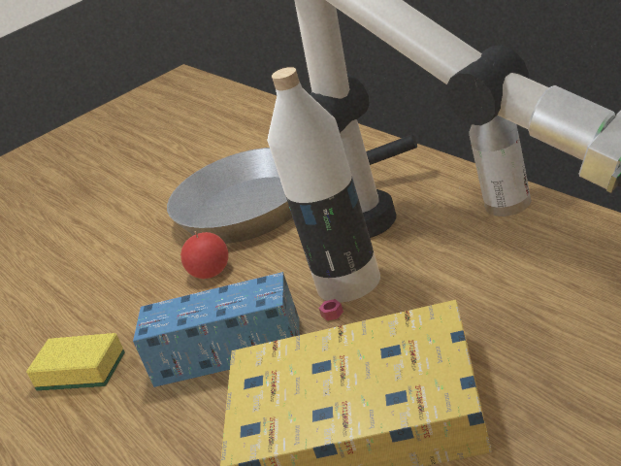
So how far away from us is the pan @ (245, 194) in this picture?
167.6 centimetres
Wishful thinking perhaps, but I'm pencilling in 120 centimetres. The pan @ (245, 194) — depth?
167.6 centimetres
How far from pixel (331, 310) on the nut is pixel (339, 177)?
17.4 centimetres
